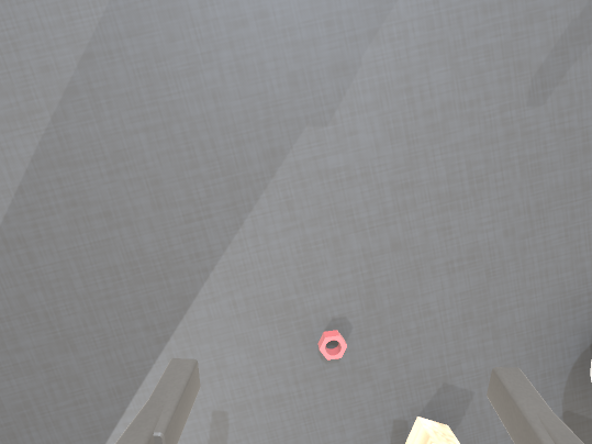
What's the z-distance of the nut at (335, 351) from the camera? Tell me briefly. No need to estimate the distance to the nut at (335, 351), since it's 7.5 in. 7.5 in, going by the figure you gave.
